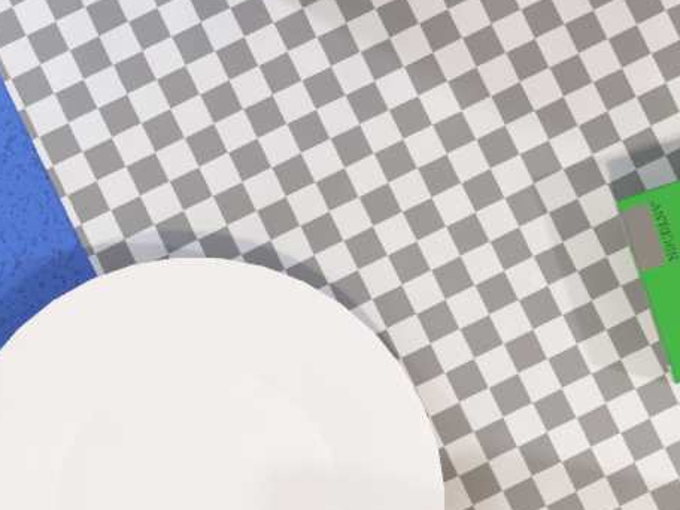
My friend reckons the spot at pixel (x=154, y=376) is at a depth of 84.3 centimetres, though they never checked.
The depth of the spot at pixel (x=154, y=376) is 111.6 centimetres.
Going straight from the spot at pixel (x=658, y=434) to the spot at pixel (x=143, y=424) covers 22.7 centimetres.
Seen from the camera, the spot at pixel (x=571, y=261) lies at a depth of 110.6 centimetres.
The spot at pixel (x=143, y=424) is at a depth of 111.5 centimetres.
